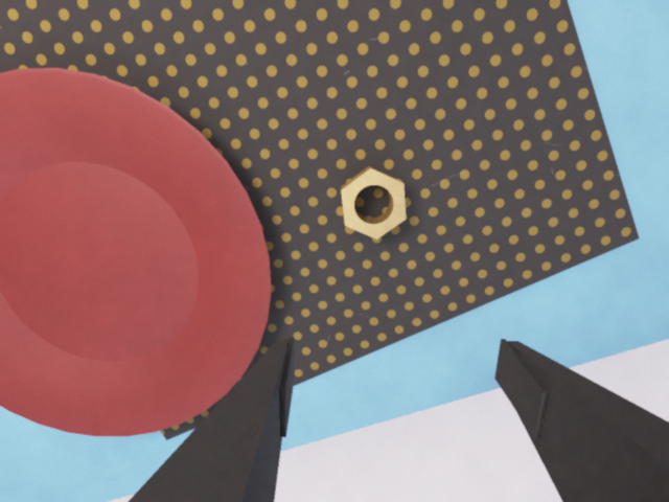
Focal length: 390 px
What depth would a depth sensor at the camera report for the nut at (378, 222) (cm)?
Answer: I'd estimate 25.1 centimetres.
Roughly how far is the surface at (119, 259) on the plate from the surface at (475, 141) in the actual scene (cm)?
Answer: Roughly 25.2 centimetres.
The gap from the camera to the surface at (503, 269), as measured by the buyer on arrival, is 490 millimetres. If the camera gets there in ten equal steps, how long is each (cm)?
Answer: That would be 4.9 centimetres.
